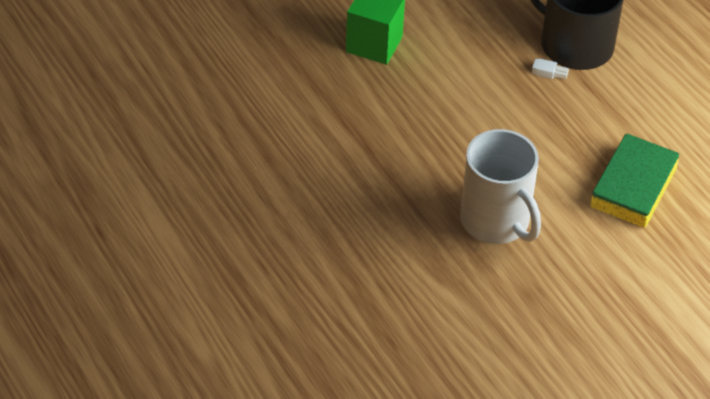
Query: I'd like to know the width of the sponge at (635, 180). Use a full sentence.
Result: For the sponge at (635, 180), the width is 0.07 m.
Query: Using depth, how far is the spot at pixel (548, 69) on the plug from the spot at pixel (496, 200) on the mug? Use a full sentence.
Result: Going straight from the spot at pixel (548, 69) on the plug to the spot at pixel (496, 200) on the mug covers 0.27 m.
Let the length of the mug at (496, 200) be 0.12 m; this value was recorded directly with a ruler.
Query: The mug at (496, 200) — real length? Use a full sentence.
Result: The overall length of the mug at (496, 200) works out to 0.12 m.
